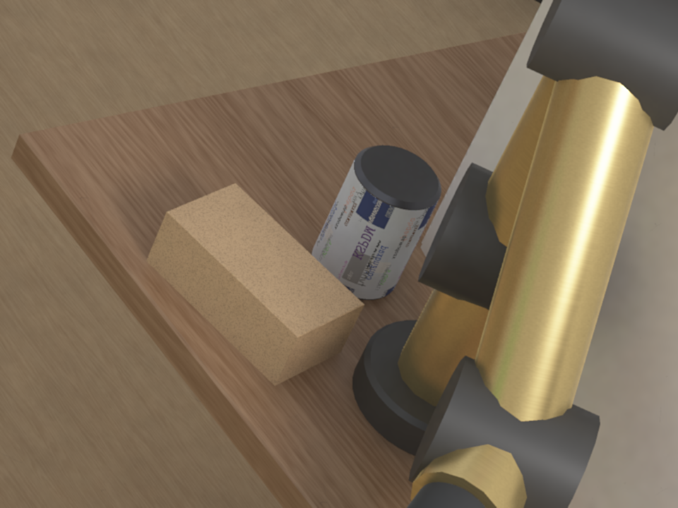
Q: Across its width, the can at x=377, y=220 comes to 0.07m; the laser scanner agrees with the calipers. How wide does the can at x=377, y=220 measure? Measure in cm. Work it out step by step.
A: Physical size ≈ 7.0 cm (your figure)
Answer: 7.0 cm
